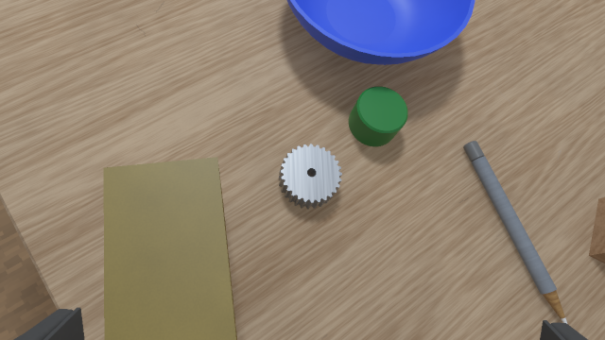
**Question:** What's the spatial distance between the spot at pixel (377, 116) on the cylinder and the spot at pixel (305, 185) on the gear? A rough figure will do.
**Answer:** 0.07 m

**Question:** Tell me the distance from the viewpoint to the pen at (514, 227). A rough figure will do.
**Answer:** 0.28 m

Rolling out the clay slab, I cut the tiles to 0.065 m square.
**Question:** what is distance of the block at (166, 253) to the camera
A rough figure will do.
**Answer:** 0.17 m

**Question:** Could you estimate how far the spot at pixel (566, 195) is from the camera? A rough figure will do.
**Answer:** 0.3 m

